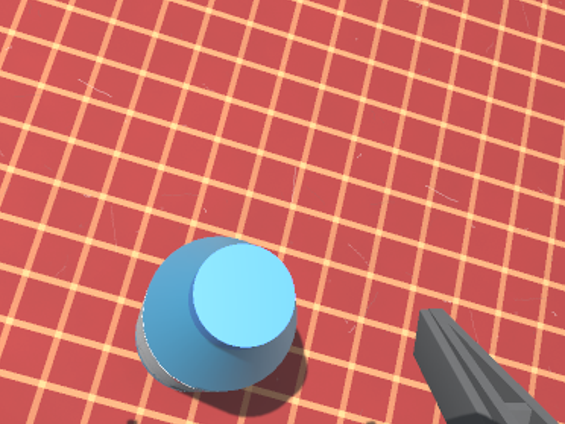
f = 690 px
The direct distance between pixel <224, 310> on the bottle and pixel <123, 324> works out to 14 cm.
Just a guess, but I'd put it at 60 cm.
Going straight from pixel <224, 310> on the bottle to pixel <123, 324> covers 14 cm.
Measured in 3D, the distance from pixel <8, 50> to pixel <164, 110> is 9 cm.
